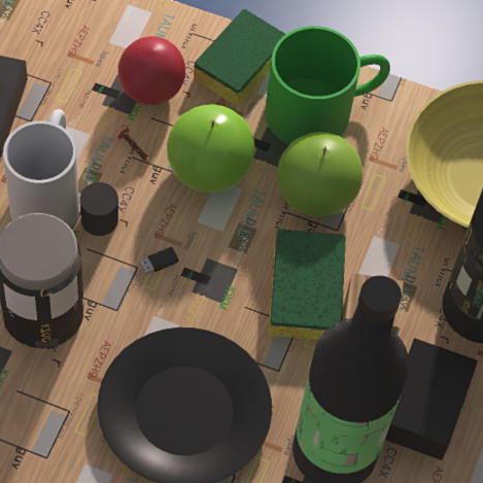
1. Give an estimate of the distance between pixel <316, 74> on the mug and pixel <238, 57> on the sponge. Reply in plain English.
The distance is about 0.08 m.
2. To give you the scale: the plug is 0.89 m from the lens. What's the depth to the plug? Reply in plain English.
The stated value is 0.89 m.
